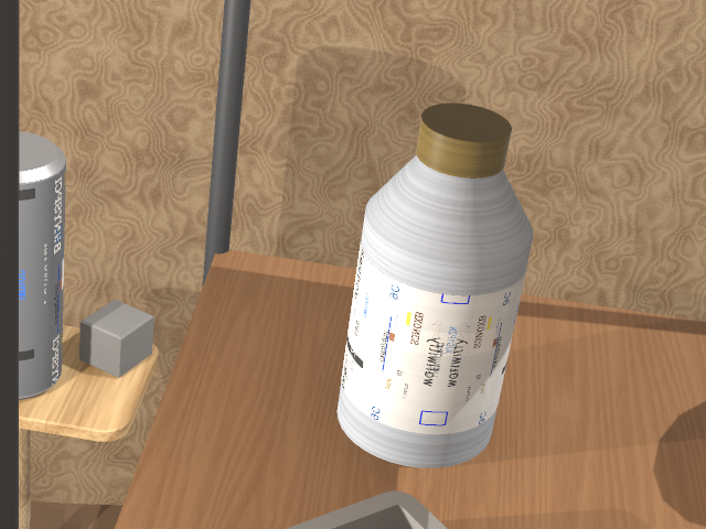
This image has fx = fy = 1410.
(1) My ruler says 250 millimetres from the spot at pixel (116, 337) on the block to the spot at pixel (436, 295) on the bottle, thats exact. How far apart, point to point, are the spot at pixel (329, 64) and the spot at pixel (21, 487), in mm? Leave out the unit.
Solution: 348
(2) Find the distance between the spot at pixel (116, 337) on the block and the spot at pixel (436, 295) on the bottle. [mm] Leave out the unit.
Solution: 250
